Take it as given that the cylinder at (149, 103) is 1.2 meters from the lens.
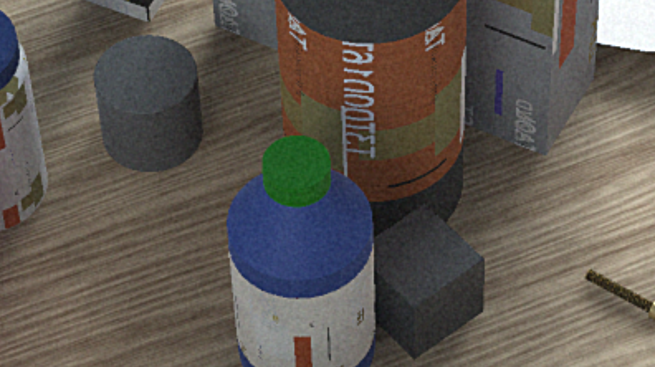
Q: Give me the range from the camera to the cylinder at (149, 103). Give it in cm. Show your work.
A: Depth = 120.0 cm (from the question)
There's nothing to calculate: the depth is 120.0 cm.
